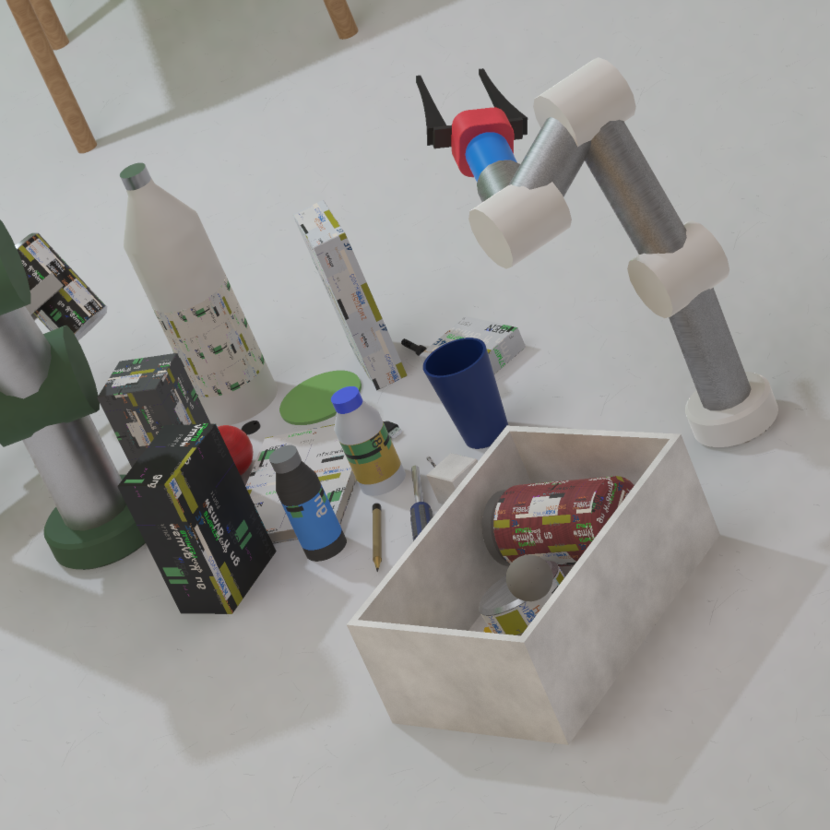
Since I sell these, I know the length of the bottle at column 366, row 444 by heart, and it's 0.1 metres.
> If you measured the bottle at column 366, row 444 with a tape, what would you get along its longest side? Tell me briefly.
I'll go with the given 0.1 metres.
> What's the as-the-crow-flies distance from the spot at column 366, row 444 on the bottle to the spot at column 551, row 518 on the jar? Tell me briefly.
I get 0.3 metres.
